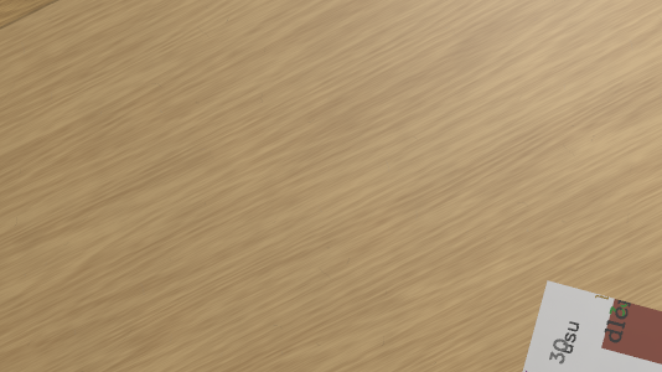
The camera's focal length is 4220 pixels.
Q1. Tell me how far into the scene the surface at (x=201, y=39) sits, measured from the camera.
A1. ~2.82 meters

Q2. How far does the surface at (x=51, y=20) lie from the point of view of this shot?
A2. ~2.82 meters

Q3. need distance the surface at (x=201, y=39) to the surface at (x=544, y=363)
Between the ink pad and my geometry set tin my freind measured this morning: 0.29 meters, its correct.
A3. ~0.32 meters

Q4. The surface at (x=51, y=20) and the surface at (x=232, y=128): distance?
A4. ~0.14 meters

